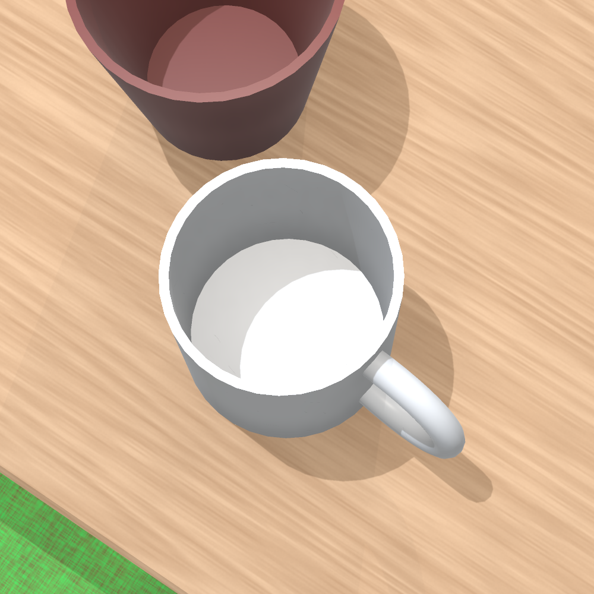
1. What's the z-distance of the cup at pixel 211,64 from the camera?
Somewhere near 21.7 inches.
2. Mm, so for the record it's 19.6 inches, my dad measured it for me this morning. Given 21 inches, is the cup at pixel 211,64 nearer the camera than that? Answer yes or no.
yes
